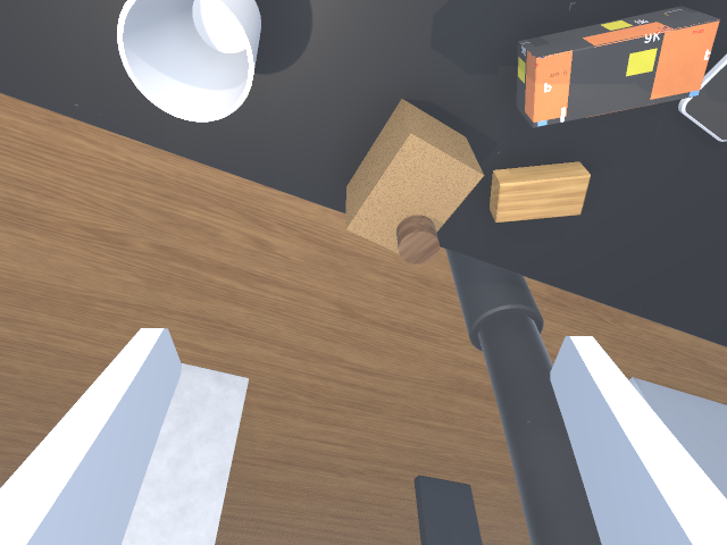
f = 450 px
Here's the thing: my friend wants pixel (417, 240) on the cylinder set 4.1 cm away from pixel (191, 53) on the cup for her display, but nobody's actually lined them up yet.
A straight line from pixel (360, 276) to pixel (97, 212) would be 83.7 cm long.
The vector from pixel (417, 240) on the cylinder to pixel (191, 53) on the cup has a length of 21.6 cm.
